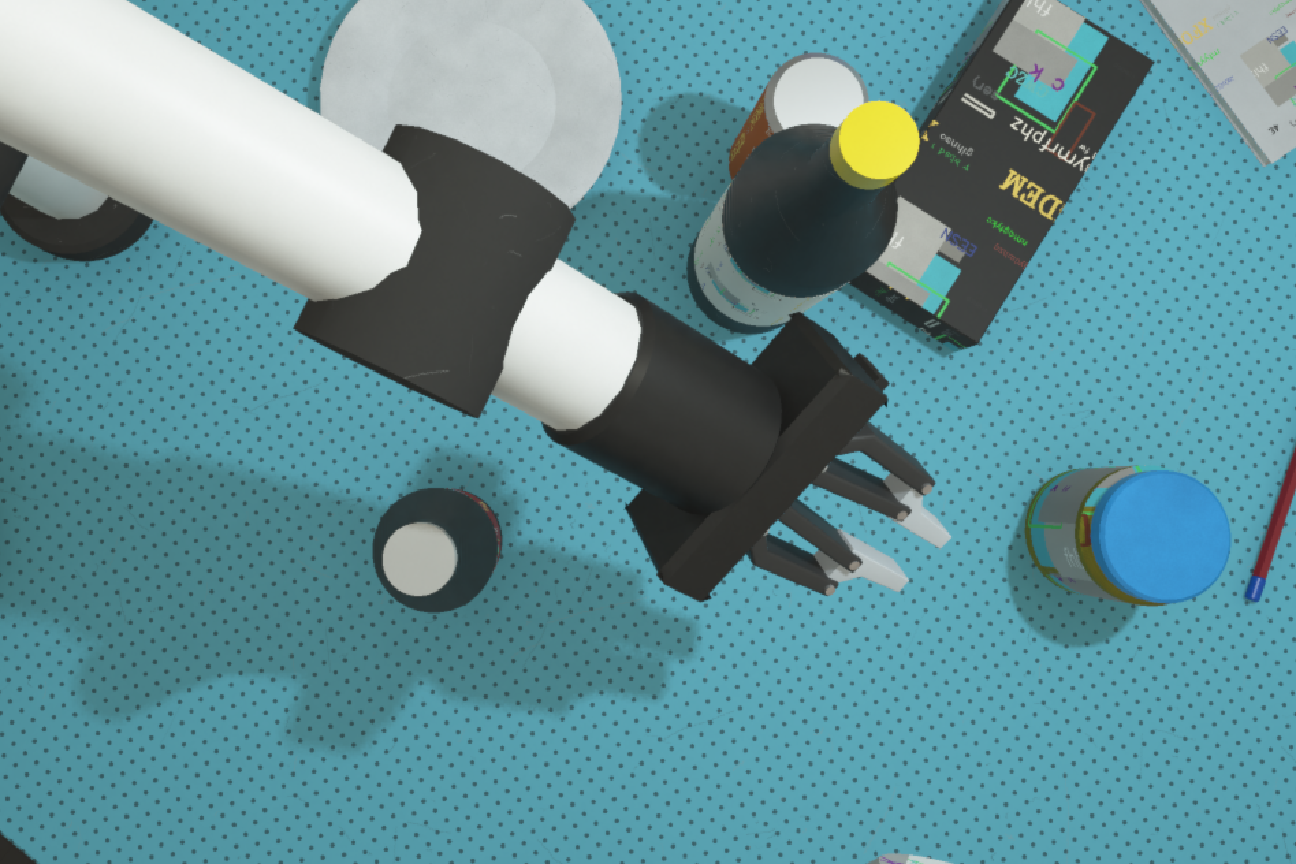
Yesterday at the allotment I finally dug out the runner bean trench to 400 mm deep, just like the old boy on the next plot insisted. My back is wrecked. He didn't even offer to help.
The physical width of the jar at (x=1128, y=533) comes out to 69 mm.
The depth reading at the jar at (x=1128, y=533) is 695 mm.
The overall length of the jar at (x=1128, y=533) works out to 110 mm.
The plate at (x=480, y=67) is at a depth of 817 mm.
